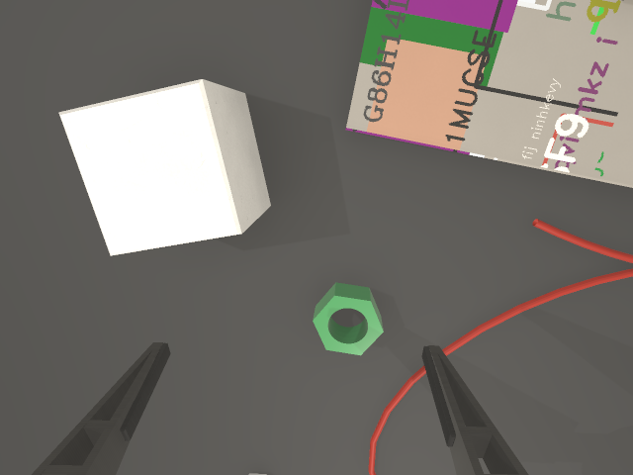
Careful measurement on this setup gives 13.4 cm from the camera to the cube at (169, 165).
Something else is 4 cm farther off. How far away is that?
17.4 cm

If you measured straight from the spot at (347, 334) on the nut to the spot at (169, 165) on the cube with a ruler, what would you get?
12.5 cm

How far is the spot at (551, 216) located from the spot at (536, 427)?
12.8 cm

